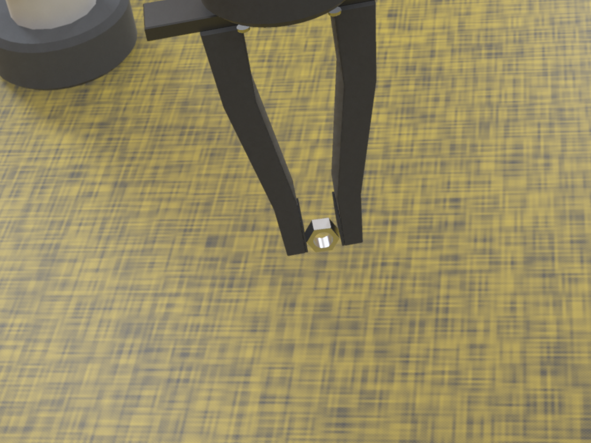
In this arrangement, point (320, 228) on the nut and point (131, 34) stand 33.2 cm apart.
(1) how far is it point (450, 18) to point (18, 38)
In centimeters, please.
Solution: ~26.9 cm
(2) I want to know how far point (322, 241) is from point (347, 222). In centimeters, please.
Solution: ~2.3 cm
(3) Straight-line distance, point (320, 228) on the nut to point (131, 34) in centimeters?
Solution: 33.2 cm
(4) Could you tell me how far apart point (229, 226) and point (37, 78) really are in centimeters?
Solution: ~19.1 cm
